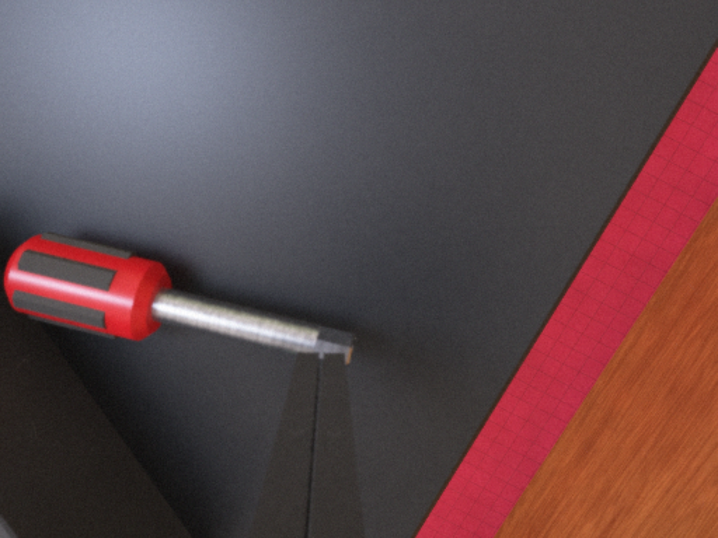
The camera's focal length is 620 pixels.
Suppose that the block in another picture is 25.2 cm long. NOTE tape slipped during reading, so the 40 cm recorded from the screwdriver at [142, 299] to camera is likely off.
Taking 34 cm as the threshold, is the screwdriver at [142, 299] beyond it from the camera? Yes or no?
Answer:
No
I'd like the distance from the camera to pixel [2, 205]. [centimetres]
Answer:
It's roughly 18.6 cm from the lens.
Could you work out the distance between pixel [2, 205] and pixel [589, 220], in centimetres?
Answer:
My estimate is 17.1 cm.
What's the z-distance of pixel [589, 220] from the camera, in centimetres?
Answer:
About 17 cm from the camera.
